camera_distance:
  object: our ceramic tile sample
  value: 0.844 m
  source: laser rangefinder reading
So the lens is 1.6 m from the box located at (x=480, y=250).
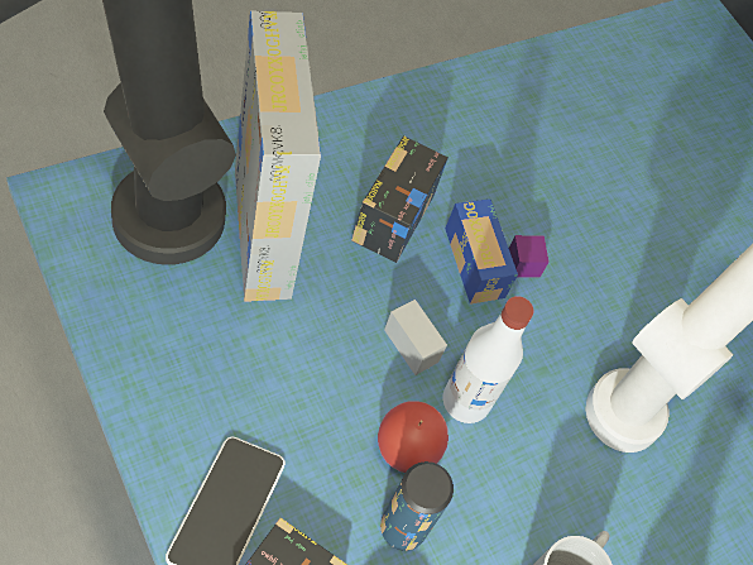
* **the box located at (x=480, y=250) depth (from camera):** 1.6 m
